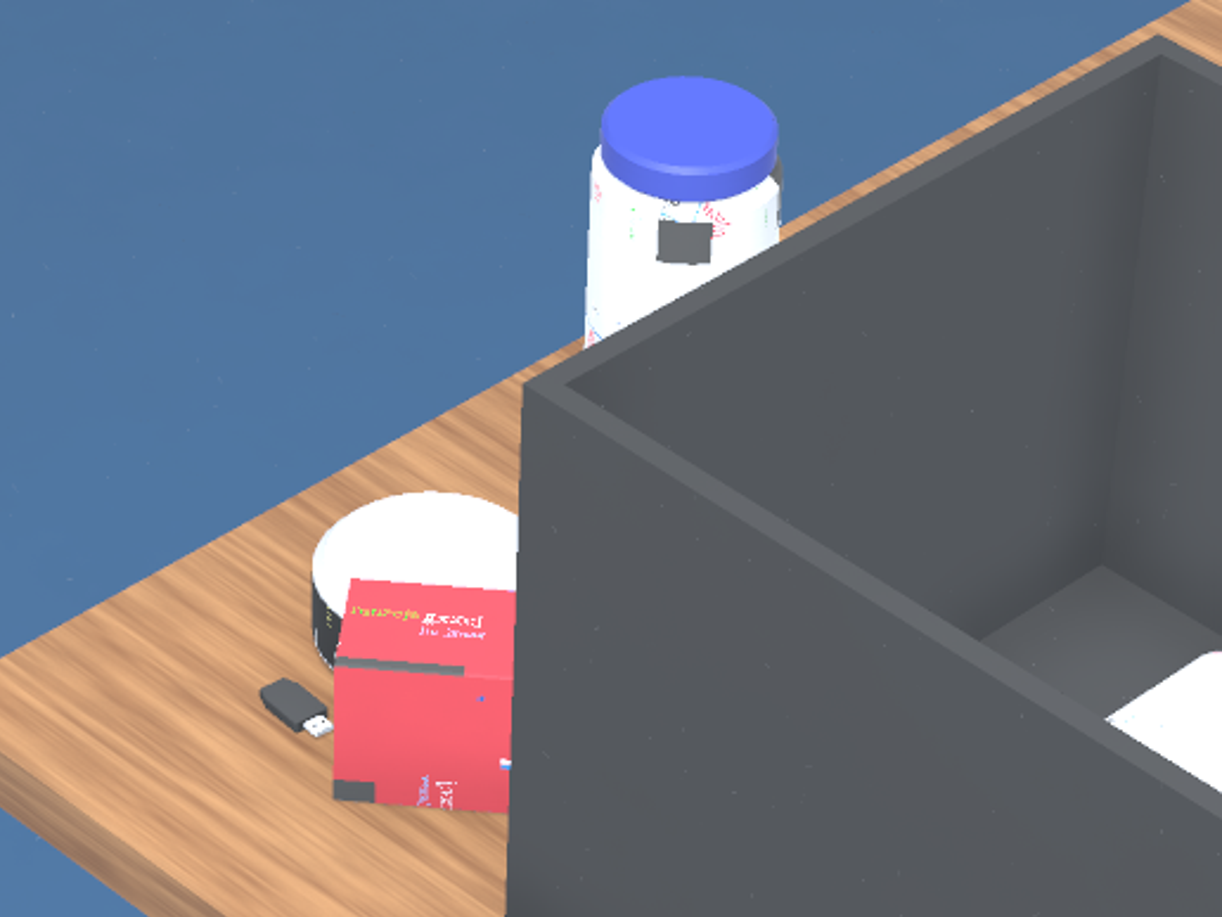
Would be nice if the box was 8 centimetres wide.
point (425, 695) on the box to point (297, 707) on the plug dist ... 8 centimetres.
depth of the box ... 180 centimetres.
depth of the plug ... 187 centimetres.
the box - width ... 6 centimetres.
